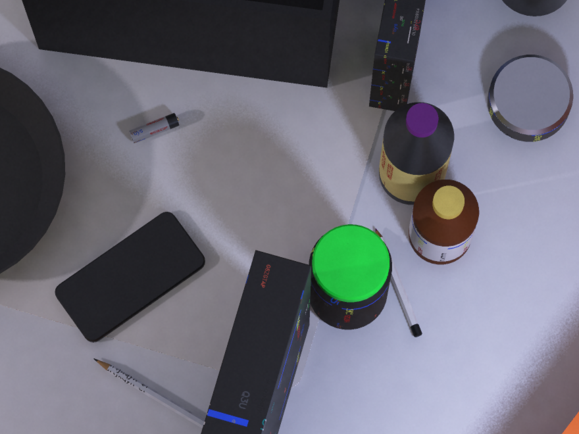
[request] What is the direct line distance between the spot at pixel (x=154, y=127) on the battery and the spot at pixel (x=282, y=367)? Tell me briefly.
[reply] I'd say 41 cm.
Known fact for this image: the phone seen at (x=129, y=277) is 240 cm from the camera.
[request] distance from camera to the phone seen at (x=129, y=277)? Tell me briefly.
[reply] The camera is 240 cm from the phone seen at (x=129, y=277).
